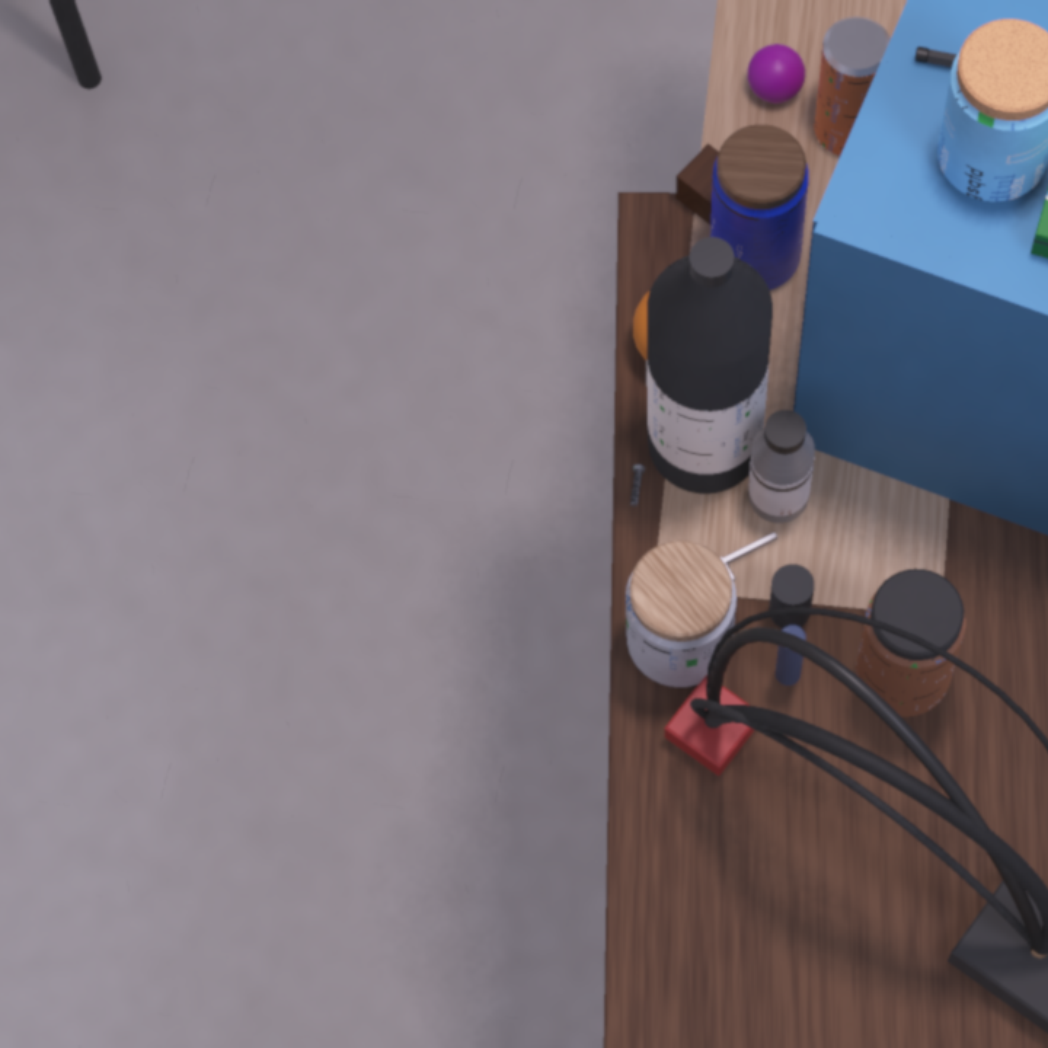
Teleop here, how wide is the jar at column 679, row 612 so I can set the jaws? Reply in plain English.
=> Looks like 0.08 m.
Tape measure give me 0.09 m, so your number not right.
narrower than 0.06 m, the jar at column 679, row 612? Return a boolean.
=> False
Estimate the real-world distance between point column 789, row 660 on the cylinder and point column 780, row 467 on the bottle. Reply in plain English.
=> Straight line: 0.16 m.
